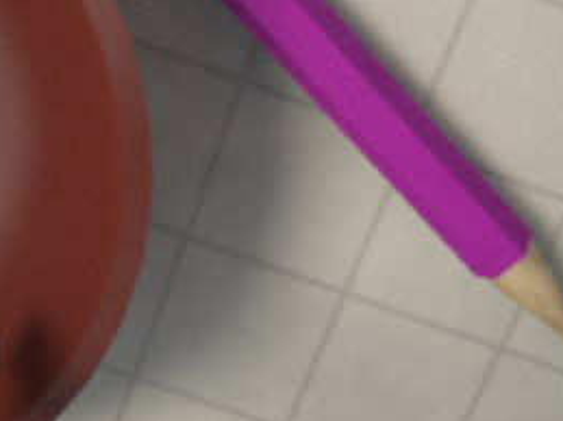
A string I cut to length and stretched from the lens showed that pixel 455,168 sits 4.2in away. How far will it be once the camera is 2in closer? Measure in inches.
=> 2.2
